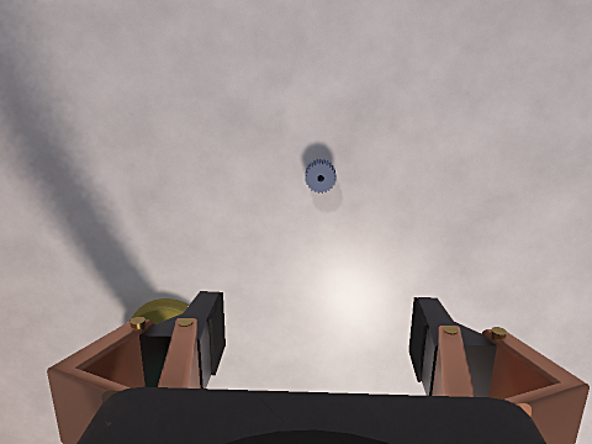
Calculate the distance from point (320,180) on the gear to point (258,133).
Approximately 7.5 centimeters
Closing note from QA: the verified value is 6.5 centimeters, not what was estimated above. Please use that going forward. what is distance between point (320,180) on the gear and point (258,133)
6.5 centimeters
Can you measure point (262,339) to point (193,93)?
Approximately 23.8 centimeters
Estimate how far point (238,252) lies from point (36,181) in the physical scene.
Approximately 18.4 centimeters
